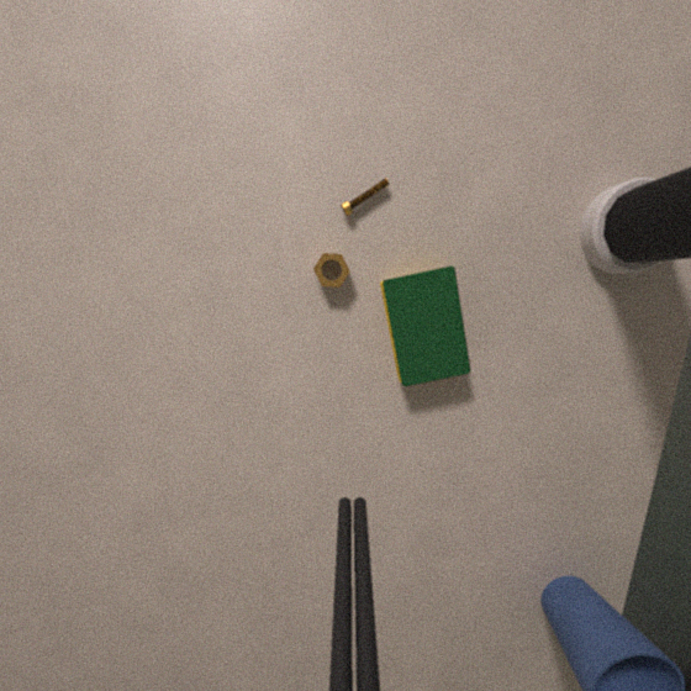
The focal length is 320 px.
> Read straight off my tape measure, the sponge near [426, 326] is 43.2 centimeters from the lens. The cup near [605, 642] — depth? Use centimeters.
42.1
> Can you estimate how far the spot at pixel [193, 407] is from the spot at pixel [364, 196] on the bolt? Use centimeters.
38.9
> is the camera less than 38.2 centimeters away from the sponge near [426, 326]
no
